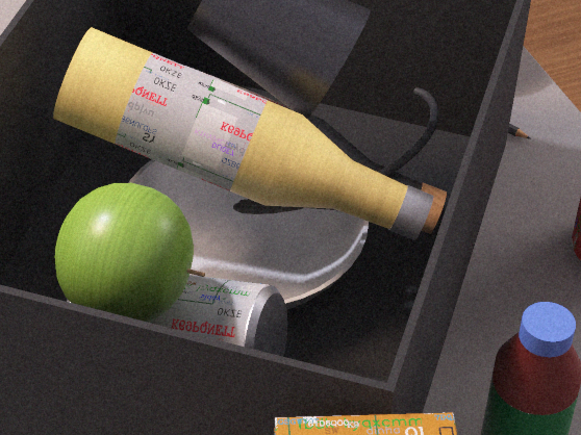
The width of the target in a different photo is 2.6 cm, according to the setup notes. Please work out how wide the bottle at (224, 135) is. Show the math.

Depth ≈ 94.6 cm
Opposite edges: (228, 189), (265, 100)
Size in the image = sqrt((265 - 228)^2 + (189 - 100)^2) = 96 px
Focal length ≈ 1580 px
Actual size = depth * size in the image / focal length = 94.6 * 96 / 1580 = 5.7 cm
